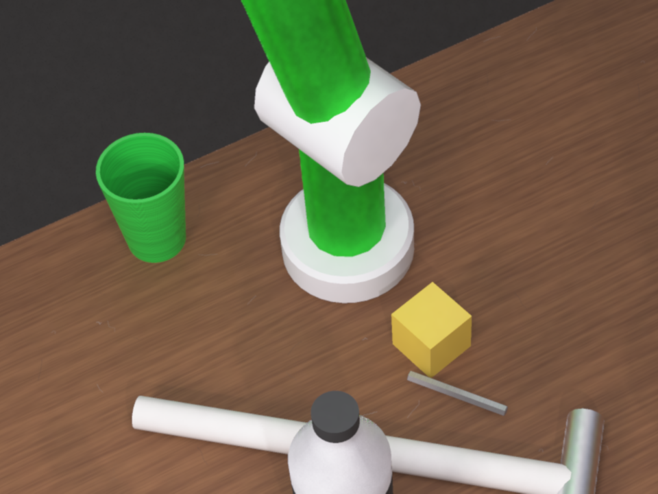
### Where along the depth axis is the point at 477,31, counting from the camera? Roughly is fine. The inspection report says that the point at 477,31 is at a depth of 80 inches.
80 inches

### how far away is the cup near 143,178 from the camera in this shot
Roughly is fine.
42 inches

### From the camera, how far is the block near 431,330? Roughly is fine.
39 inches

